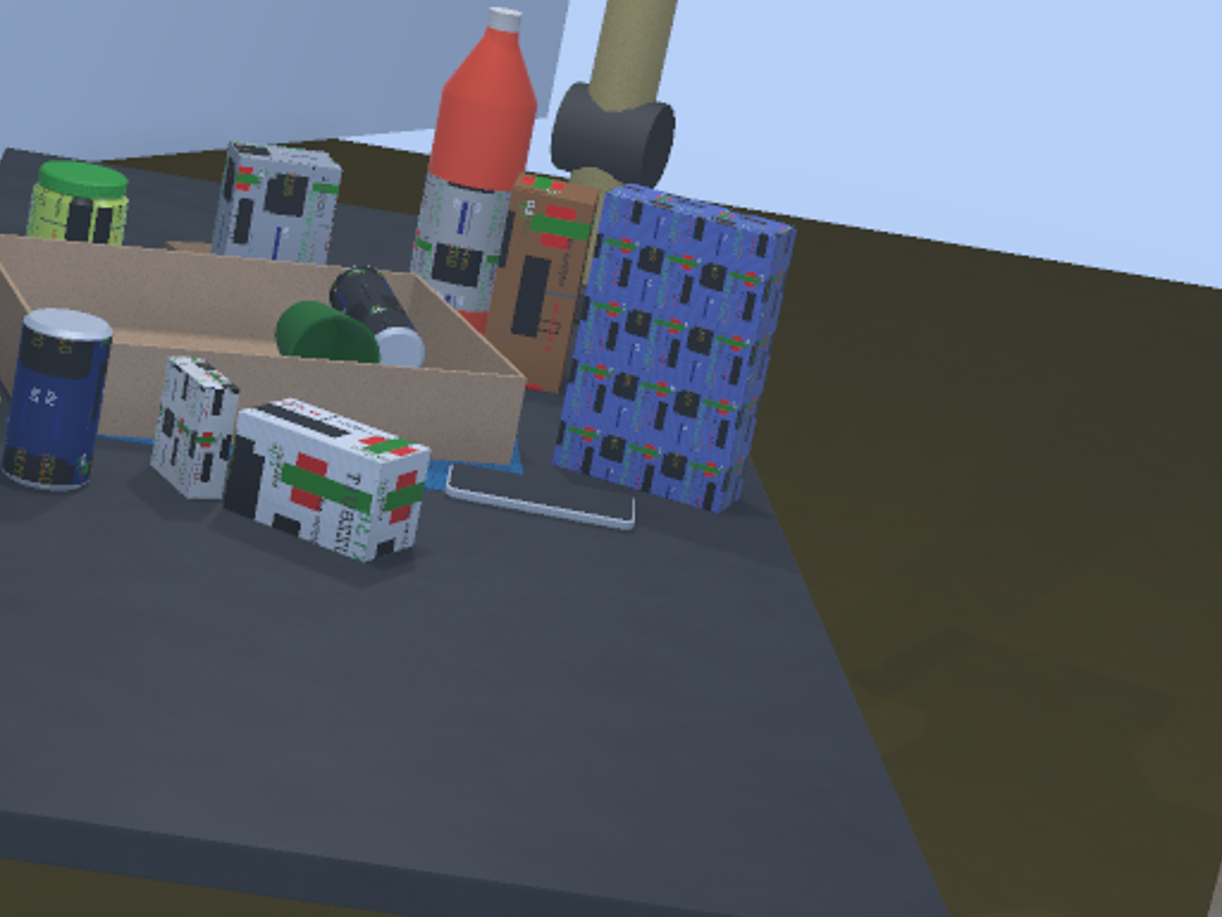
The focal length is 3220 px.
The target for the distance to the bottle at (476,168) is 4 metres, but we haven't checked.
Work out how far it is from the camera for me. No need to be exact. 2.9 metres.
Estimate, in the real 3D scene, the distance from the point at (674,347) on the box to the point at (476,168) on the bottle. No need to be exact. 0.4 metres.
